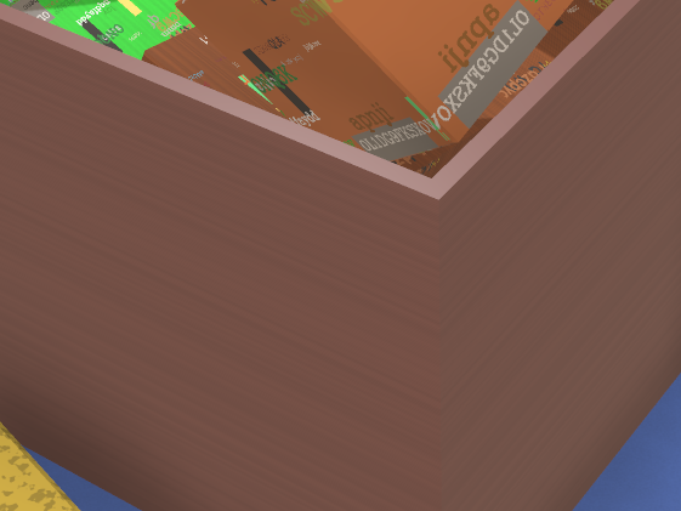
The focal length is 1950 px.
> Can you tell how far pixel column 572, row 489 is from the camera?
around 57.3 centimetres
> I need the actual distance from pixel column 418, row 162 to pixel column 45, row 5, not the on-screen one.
around 21.1 centimetres
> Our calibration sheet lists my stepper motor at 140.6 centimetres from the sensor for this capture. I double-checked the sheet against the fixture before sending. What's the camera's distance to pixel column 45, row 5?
around 69.8 centimetres
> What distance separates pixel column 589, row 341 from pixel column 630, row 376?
around 4.6 centimetres
